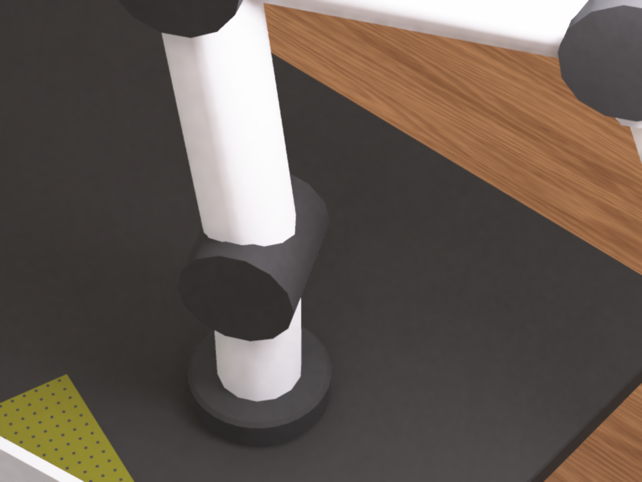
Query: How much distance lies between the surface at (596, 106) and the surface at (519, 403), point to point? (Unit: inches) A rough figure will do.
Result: Approx. 17 inches.
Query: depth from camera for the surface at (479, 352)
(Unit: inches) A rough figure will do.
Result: Approx. 61 inches.
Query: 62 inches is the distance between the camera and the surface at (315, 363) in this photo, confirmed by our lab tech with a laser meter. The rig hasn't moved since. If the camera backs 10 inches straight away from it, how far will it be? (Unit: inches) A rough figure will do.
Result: 72 inches.
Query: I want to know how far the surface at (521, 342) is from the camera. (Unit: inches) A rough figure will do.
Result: Approx. 65 inches.
